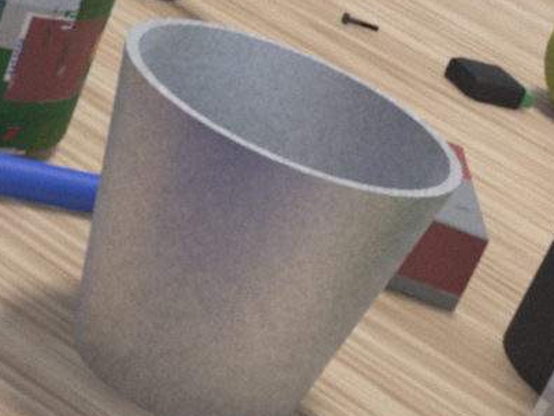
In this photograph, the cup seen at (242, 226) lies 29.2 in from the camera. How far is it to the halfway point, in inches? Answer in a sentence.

That would be 14.6 in.

